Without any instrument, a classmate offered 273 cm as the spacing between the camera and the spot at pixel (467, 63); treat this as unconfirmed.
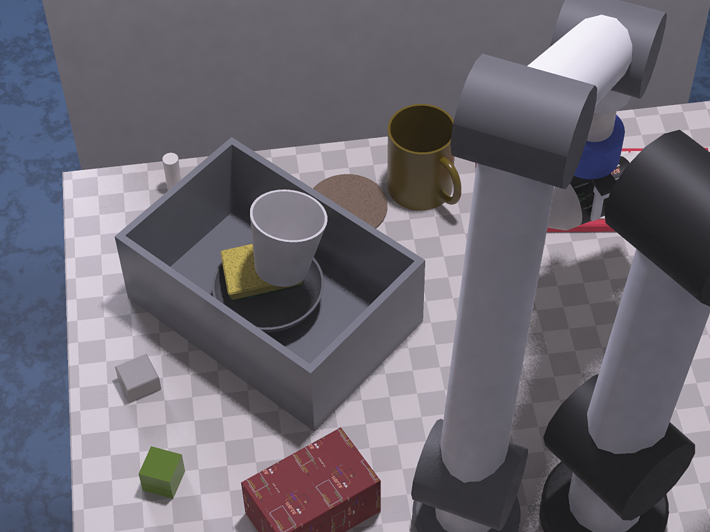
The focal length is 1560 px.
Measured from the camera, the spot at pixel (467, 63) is 233 cm away.
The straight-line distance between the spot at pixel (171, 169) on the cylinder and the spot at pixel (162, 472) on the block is 43 cm.
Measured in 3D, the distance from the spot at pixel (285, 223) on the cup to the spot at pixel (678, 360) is 57 cm.
